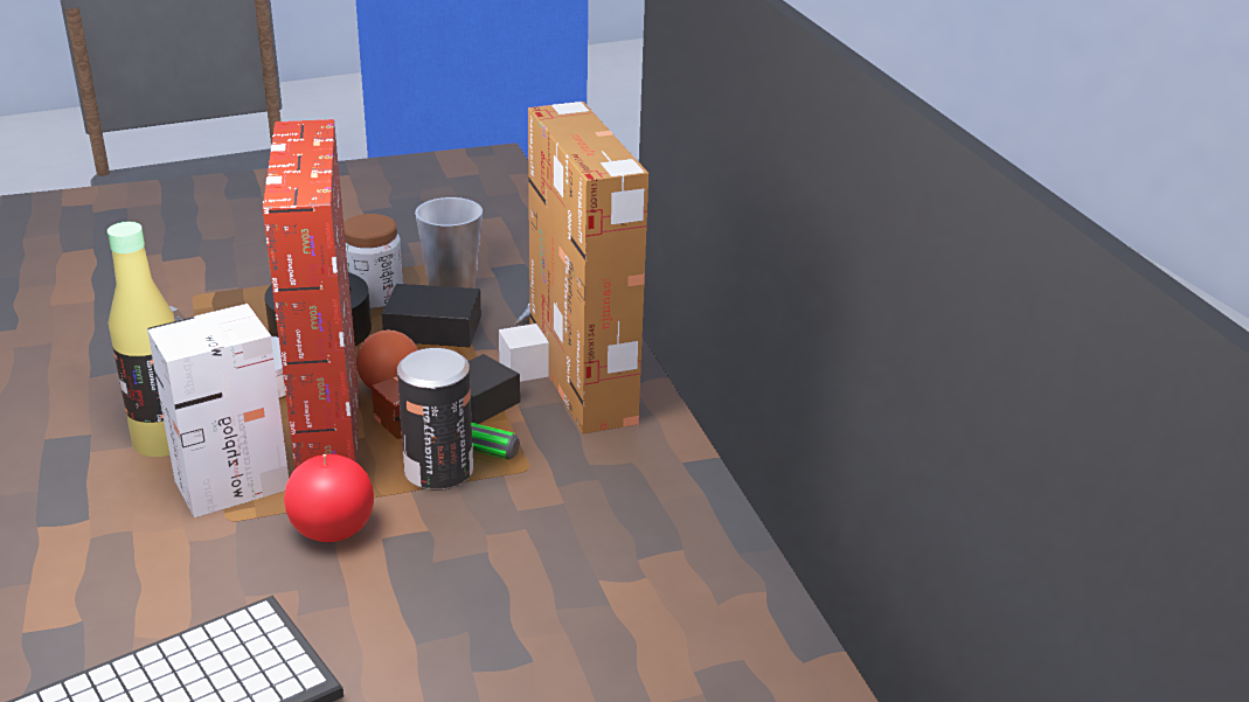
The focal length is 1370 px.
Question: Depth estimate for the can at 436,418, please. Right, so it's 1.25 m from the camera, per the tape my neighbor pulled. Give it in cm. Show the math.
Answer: Depth = 125.0 cm (from the question)
Answer: 125.0 cm
